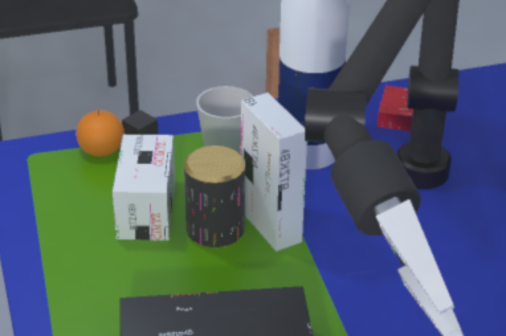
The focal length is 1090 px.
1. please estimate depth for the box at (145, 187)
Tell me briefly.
The depth at the box at (145, 187) is 132 centimetres.
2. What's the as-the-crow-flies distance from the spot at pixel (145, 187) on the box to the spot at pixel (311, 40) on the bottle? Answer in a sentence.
The 3D distance between the spot at pixel (145, 187) on the box and the spot at pixel (311, 40) on the bottle comes to 28 centimetres.
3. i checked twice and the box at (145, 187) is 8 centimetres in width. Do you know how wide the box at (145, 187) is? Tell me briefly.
For the box at (145, 187), the width is 8 centimetres.
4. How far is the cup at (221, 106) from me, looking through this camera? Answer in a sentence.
The cup at (221, 106) has a depth from the camera of 157 centimetres.
